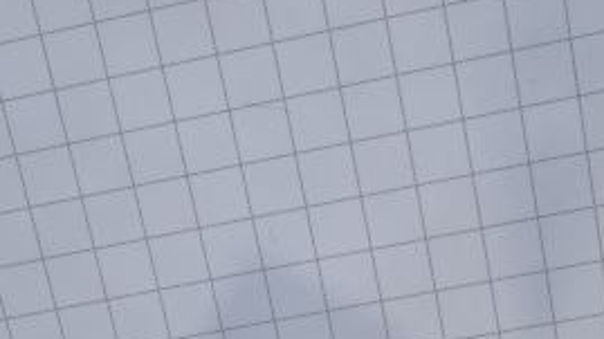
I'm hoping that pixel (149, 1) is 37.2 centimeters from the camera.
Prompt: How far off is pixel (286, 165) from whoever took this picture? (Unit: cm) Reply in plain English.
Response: That's 15.7cm.

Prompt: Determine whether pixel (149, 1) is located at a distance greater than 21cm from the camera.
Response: nope

